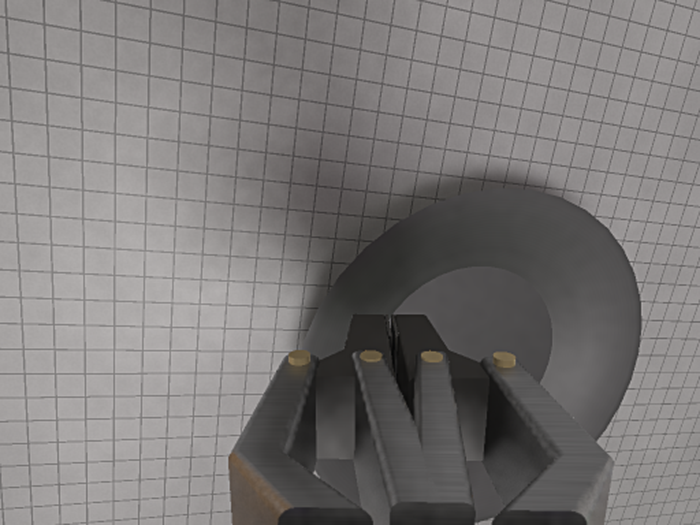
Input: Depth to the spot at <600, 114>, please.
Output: approx. 17.4 cm
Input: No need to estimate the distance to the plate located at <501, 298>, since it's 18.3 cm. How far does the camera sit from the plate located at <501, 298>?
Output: 18.3 cm
